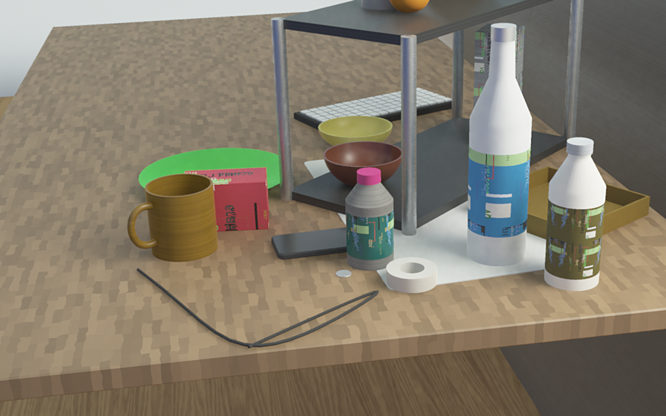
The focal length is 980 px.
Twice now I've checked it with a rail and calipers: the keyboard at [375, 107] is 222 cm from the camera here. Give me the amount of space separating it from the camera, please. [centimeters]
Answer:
222 cm.
